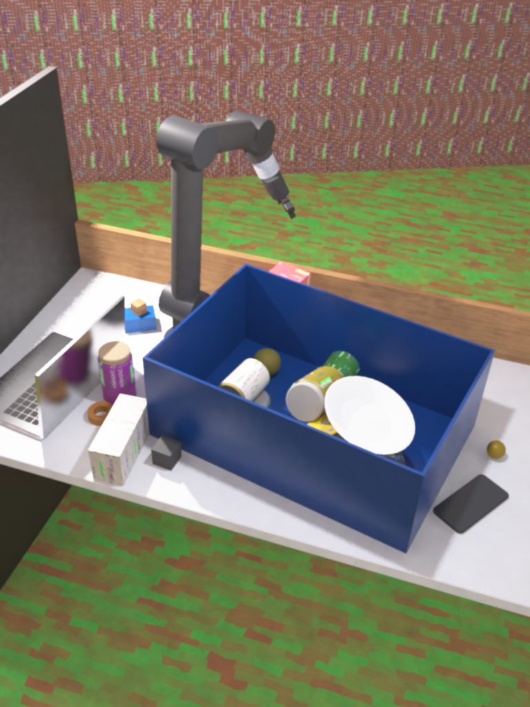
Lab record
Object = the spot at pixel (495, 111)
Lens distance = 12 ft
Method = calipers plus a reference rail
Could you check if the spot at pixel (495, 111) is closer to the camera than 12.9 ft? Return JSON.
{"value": true}
